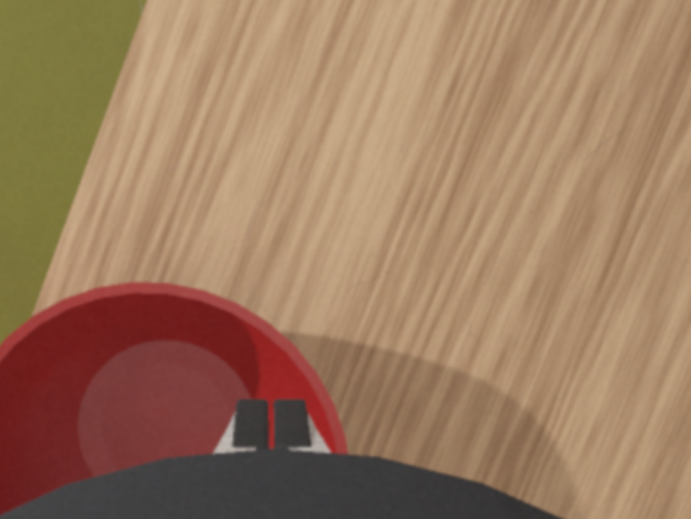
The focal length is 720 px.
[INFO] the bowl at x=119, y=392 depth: 23.3 cm
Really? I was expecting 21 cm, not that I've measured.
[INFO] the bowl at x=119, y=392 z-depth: 23.3 cm
